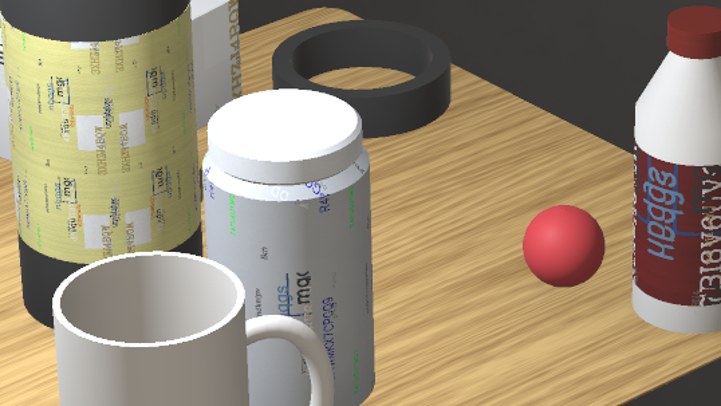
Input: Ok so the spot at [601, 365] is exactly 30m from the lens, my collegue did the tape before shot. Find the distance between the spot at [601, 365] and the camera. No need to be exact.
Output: Roughly 1.6m. The 30m figure must have the wrong number or unit.
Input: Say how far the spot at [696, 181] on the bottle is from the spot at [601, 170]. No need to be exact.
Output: About 0.2m.
